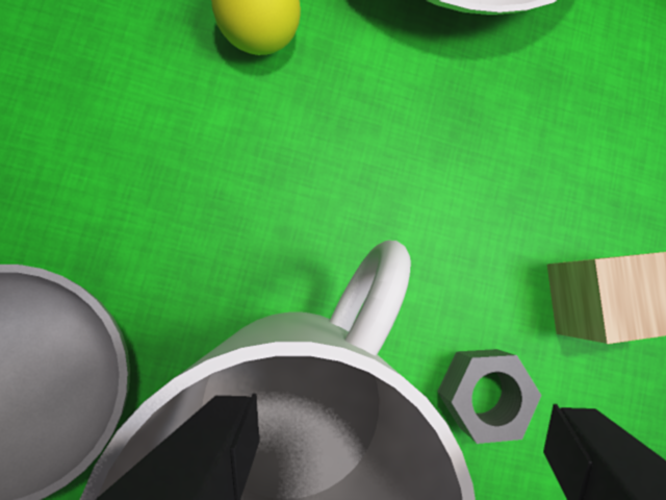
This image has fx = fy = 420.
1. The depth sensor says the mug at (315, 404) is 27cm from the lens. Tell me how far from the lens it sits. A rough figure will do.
27cm
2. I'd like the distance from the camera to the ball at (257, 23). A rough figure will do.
Around 25cm
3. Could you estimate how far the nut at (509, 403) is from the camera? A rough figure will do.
Around 27cm
